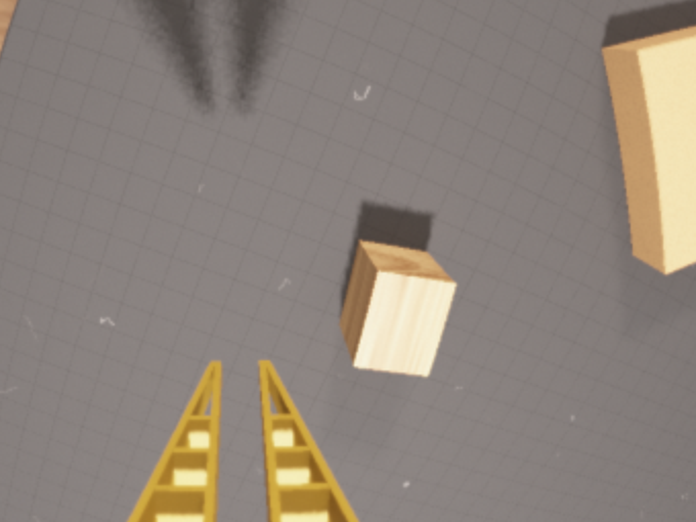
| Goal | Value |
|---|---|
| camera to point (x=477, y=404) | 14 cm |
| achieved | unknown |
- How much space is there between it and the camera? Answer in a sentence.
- I'd estimate 30.2 cm.
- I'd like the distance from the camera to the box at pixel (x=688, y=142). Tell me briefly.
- Estimated at 24.4 cm.
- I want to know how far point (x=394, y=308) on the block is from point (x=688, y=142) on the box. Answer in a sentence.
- That's roughly 15.2 cm.
